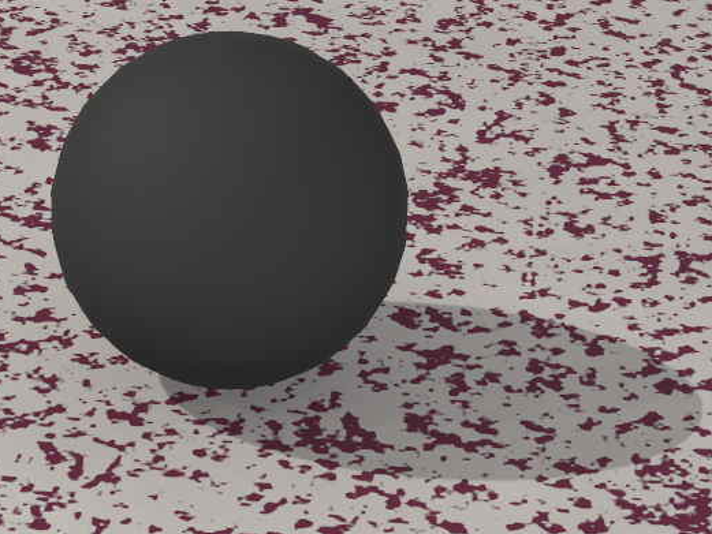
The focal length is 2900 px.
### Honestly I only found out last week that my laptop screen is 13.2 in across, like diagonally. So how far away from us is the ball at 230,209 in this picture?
Its depth is about 20 in.

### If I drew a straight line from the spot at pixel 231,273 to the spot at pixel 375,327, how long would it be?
Around 2.7 in, point to point.

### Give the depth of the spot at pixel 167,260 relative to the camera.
Approximately 20.1 in.

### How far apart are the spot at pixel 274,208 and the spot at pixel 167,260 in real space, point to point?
Roughly 0.8 in.

